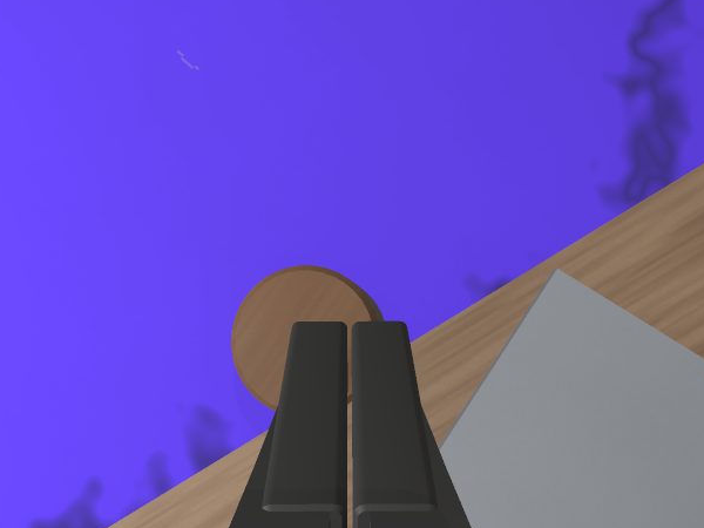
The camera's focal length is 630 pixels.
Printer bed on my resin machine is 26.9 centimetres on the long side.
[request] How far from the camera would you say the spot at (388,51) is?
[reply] about 15 centimetres
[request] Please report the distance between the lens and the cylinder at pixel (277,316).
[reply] about 11.9 centimetres
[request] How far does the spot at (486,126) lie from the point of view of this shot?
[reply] about 14.6 centimetres
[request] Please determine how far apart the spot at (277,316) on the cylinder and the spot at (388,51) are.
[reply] about 7.2 centimetres
